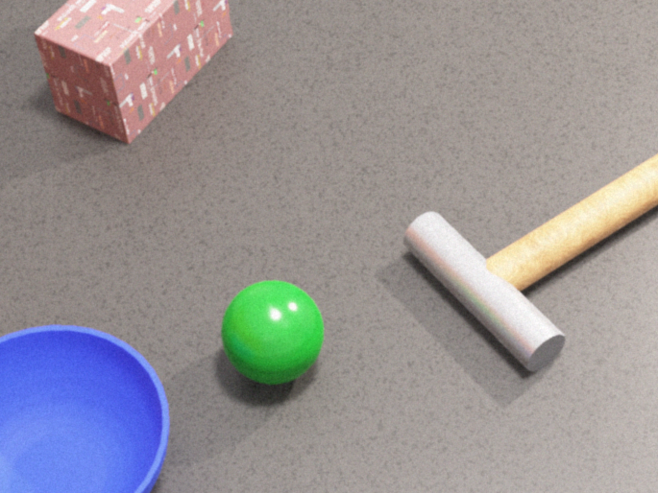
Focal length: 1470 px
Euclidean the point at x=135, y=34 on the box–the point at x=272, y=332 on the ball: 0.24 meters
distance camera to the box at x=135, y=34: 0.92 meters
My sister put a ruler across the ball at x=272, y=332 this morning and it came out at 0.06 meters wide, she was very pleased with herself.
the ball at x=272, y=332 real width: 0.06 meters
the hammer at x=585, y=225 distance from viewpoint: 0.91 meters
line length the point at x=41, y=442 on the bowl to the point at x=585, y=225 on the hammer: 0.36 meters
